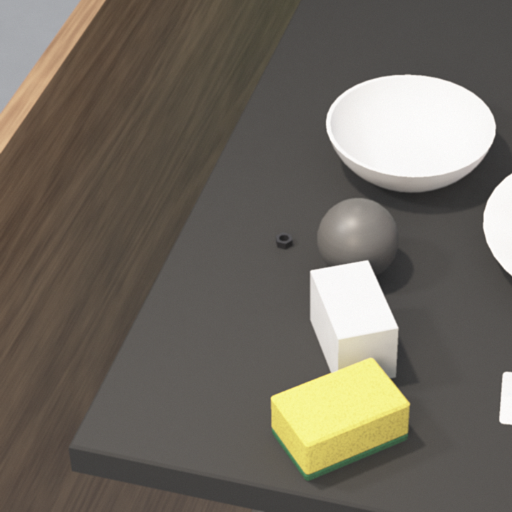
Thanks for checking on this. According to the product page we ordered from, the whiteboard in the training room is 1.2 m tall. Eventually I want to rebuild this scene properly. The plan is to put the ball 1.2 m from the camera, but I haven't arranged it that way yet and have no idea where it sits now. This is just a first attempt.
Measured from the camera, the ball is 1.322 m away.
